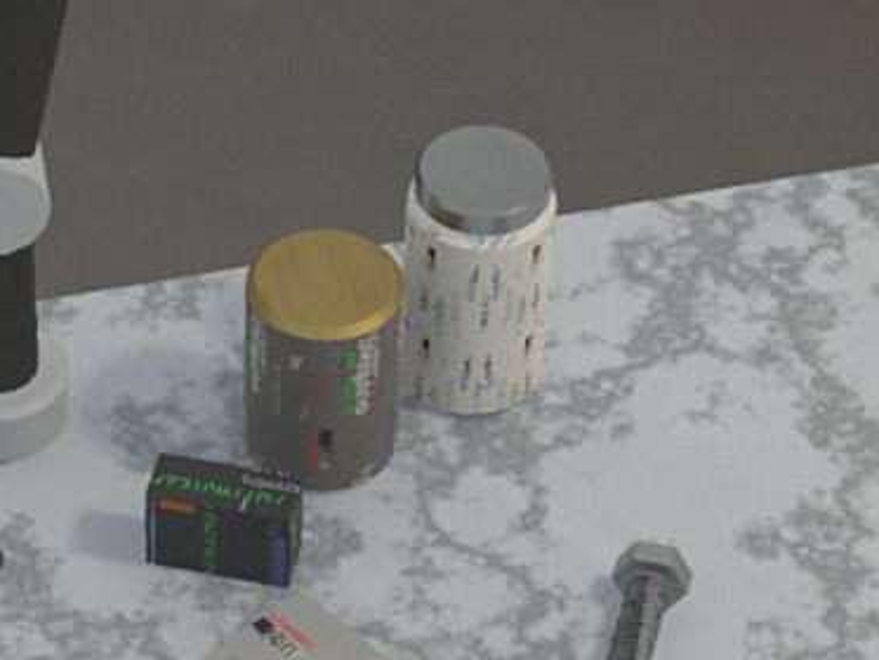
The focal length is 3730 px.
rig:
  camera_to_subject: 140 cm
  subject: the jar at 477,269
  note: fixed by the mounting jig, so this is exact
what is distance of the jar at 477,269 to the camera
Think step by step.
Distance from the camera = 140.0 cm (given)
Answer: 140.0 cm
